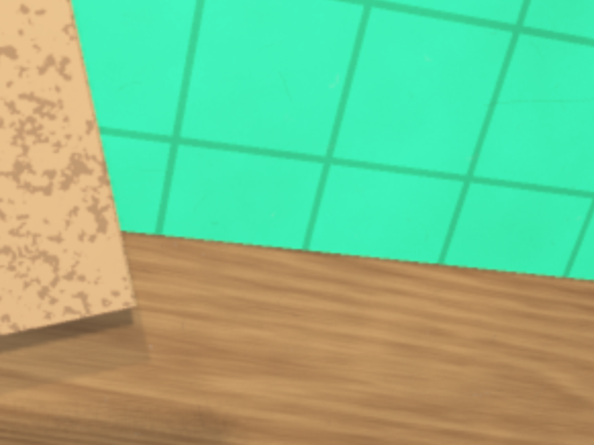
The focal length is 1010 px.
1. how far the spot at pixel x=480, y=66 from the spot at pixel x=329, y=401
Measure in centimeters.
About 12.1 cm.
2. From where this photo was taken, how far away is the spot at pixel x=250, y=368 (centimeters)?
About 32.8 cm.
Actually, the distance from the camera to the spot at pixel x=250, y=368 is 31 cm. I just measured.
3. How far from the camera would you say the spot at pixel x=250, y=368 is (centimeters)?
31 cm.
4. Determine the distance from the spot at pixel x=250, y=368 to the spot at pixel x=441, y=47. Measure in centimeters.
About 11 cm.
